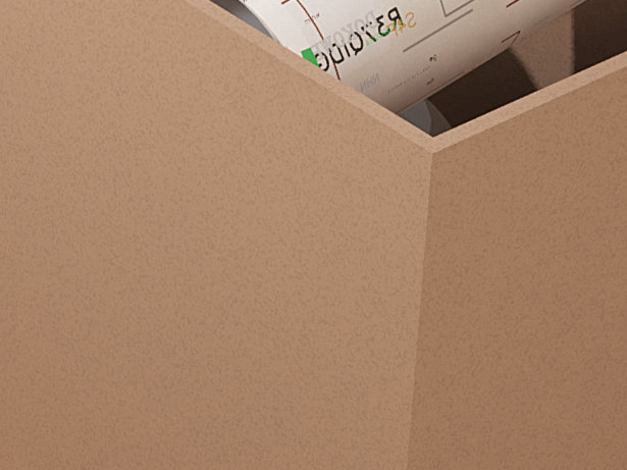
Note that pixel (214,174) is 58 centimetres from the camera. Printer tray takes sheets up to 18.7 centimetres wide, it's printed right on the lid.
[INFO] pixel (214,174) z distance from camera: 58 centimetres
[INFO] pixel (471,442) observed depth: 57.6 centimetres
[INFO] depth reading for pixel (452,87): 86.8 centimetres
